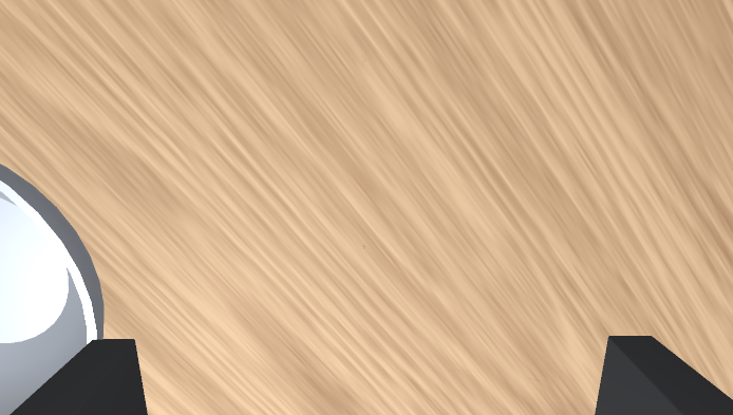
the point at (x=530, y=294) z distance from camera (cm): 18.9
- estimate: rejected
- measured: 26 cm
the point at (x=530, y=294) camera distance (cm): 26
